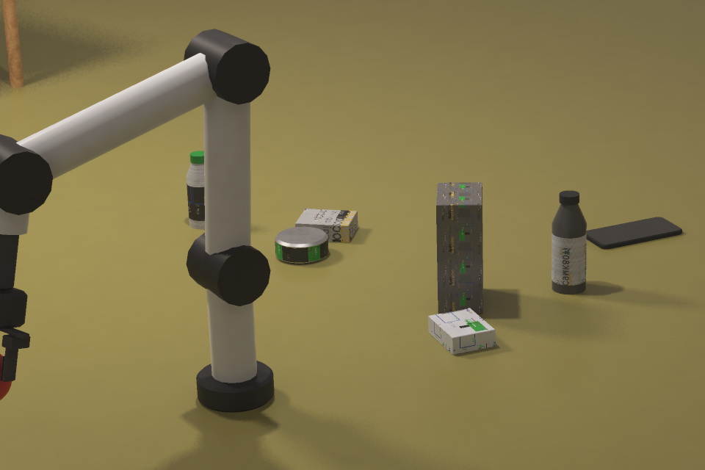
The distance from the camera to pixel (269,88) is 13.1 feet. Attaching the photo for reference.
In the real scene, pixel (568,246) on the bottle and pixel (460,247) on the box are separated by 0.6 feet, point to point.
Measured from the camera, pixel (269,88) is 13.1 feet away.
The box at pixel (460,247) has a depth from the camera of 9.3 feet.
